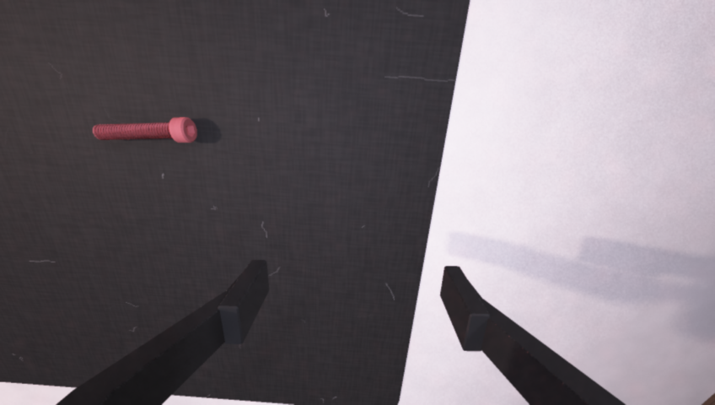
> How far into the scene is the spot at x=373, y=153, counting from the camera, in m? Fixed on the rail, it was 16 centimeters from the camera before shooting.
0.16 m.
